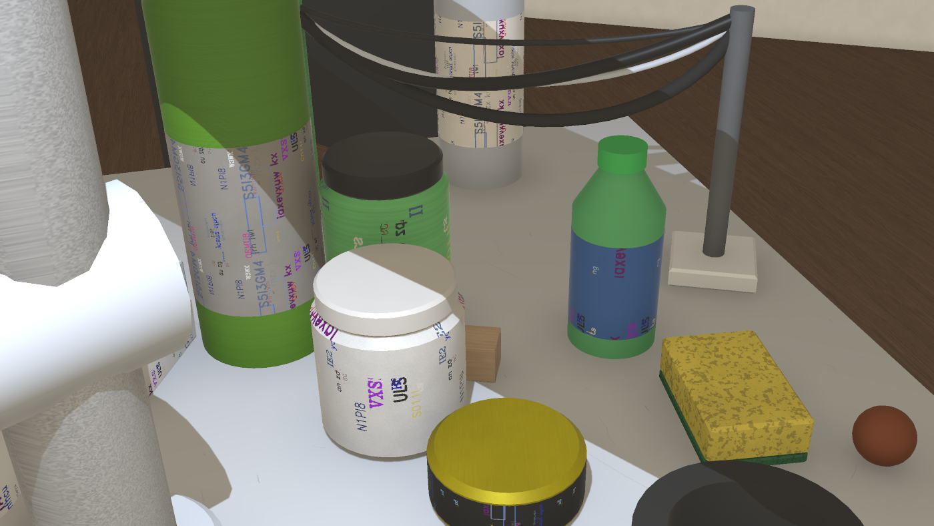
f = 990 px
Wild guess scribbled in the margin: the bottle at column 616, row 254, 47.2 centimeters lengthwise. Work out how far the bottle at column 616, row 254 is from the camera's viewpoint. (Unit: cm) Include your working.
Actual size ≈ 14.6 cm
Endpoints: (612, 358), (622, 135)
Apparent size = √((622 − 612)² + (358 − 135)²) = 223 px
Distance from the camera = focal length × actual size ÷ apparent size = 990 × 14.6 ÷ 223 = 64.8 cm
